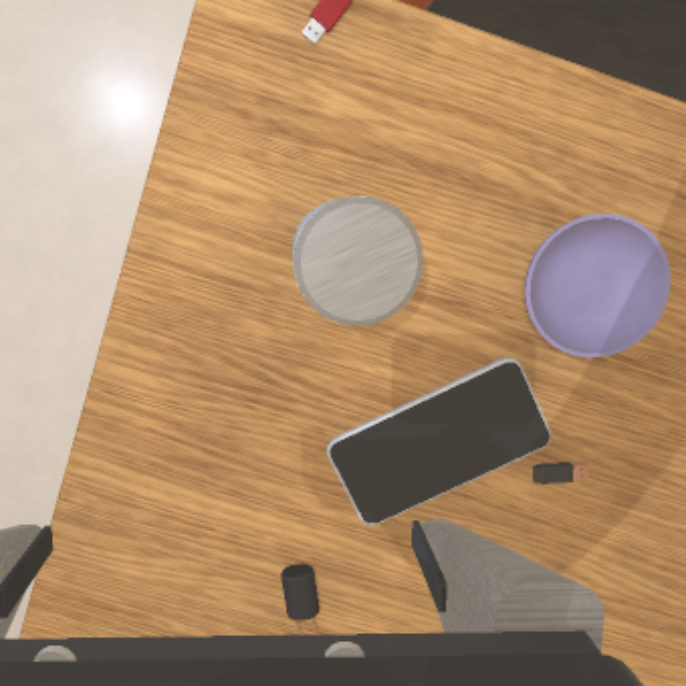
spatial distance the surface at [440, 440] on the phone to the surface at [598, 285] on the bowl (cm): 16
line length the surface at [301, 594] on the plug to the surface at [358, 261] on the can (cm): 28
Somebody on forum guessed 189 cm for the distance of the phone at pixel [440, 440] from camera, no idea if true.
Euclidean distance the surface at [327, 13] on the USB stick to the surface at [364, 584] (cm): 42
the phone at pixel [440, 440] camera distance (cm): 51
